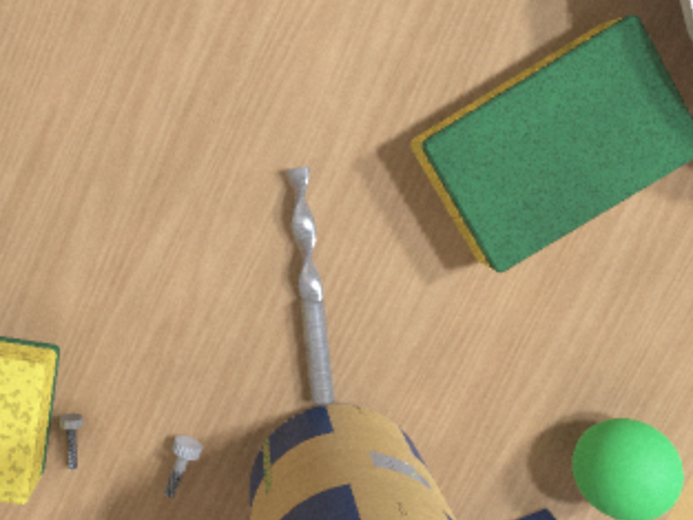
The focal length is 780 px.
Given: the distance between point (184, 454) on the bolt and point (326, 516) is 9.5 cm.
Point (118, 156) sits 29.9 cm from the camera.
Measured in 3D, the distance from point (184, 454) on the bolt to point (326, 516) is 9.5 cm.
